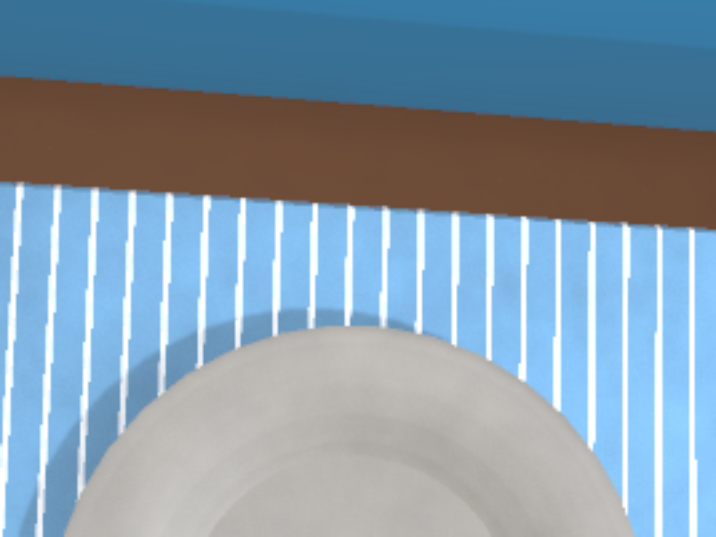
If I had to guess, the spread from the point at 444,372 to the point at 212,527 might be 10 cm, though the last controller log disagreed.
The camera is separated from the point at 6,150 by 130.8 cm.
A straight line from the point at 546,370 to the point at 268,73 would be 88.1 cm long.
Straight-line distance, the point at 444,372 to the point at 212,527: 10.1 cm.
